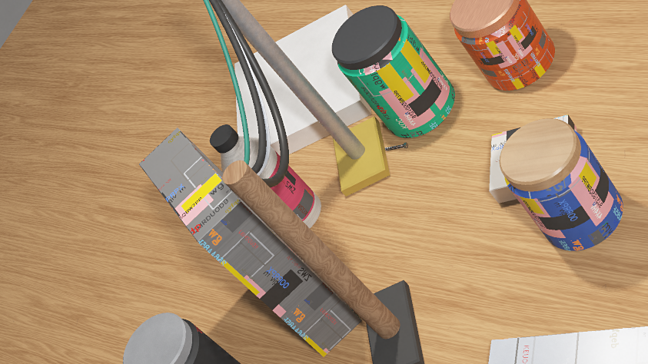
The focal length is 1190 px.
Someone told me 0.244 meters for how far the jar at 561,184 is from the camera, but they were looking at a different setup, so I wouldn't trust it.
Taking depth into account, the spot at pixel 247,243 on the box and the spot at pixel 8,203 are 0.746 meters apart.
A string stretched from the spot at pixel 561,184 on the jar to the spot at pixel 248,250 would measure 0.299 meters.
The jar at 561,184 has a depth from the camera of 1.089 meters.
